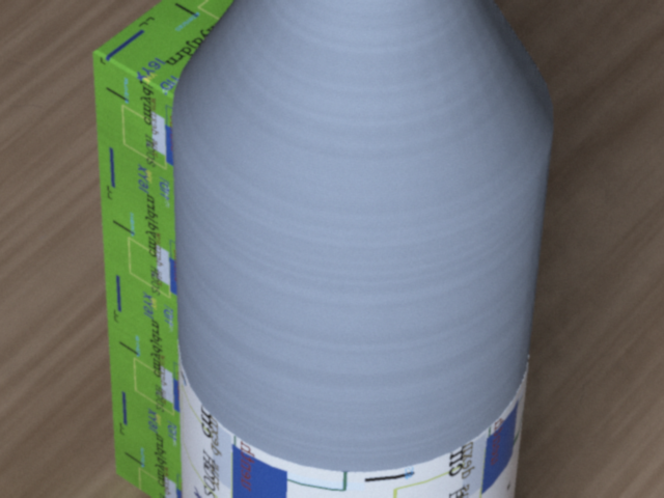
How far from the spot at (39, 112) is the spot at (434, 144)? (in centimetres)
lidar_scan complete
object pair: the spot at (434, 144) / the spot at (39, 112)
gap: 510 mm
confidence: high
51 cm.
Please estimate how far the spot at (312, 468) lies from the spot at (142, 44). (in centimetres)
About 17.8 cm.
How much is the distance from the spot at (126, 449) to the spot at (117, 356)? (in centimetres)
About 5.4 cm.
